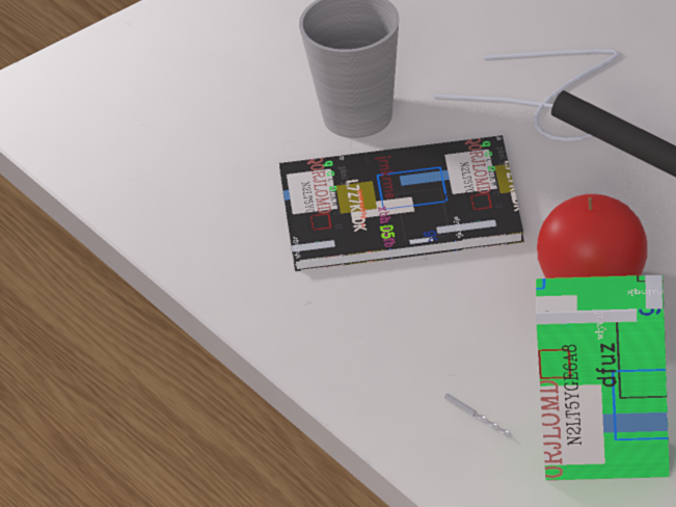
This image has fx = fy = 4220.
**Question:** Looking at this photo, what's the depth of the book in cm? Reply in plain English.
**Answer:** Somewhere near 324 centimeters.

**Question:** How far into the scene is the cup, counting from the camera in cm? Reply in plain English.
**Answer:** The cup sits about 326 centimeters away.

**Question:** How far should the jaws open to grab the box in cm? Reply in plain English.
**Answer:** I'd say 9 centimeters.

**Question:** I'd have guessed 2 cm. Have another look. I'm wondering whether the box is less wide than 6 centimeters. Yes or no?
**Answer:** no

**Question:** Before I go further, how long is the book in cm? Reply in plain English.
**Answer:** around 18 centimeters

